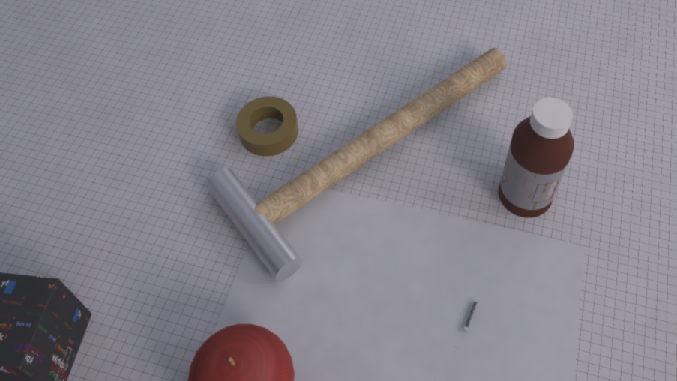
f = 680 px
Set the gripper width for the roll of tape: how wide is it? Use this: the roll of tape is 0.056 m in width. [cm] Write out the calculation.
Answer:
Physical size ≈ 5.6 cm (as stated)
No estimate is needed, so the answer is 5.6 cm.
